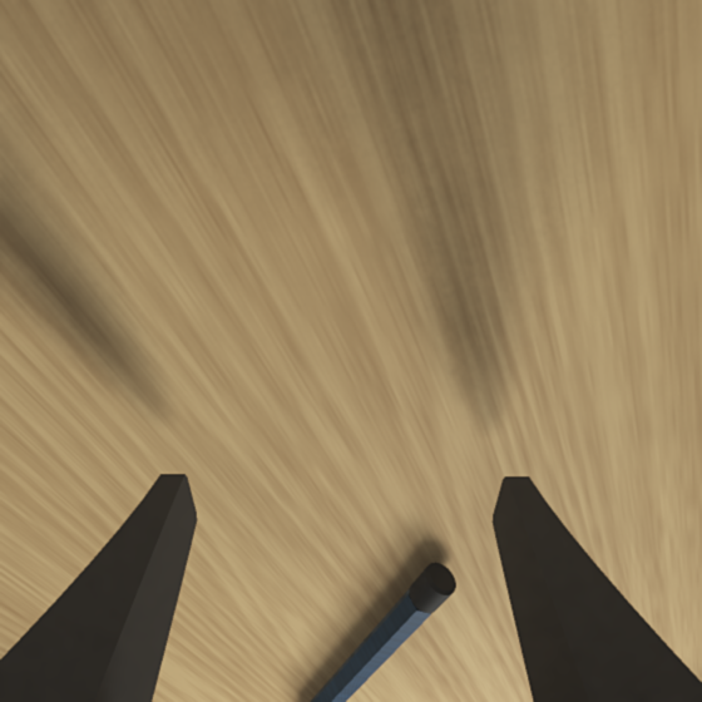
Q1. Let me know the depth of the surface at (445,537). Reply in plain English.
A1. The distance between the lens and the surface at (445,537) is 14.9 cm.

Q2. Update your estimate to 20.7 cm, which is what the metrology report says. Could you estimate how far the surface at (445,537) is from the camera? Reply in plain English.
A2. Relative to the camera, the surface at (445,537) sits at a depth of 20.7 cm.

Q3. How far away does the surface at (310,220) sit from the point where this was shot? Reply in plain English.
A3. The surface at (310,220) has a depth from the camera of 13 cm.

